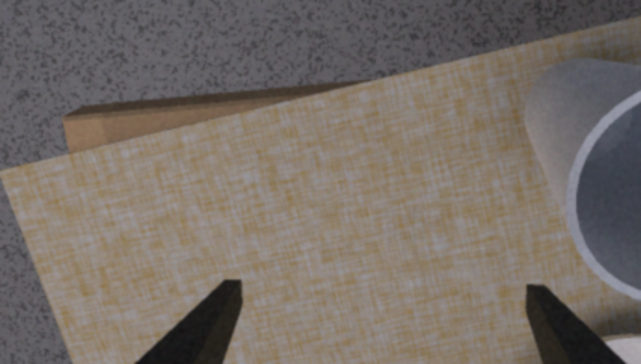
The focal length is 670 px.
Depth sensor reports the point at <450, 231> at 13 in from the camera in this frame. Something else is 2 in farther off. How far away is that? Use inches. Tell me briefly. That comes to 15 in.
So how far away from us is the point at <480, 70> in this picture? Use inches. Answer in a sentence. The distance between the lens and the point at <480, 70> is 11.9 in.
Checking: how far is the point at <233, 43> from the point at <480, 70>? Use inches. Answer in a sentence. A straight line from the point at <233, 43> to the point at <480, 70> would be 35.6 in long.
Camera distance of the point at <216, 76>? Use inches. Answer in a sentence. The point at <216, 76> has a depth from the camera of 46.5 in.
